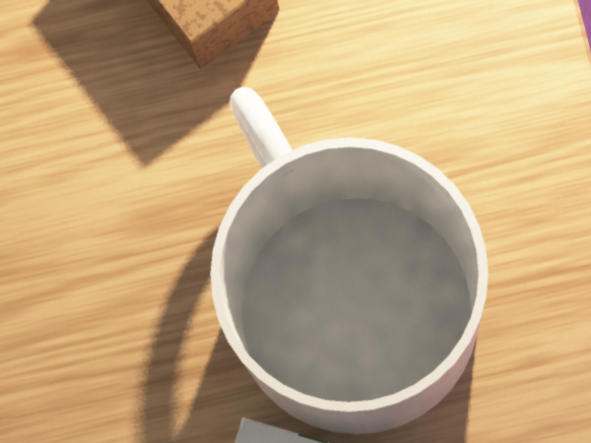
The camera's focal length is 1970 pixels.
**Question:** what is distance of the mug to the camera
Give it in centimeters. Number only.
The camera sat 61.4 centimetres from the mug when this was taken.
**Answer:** 61.4

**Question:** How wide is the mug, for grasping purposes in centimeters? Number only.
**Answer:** 7.5

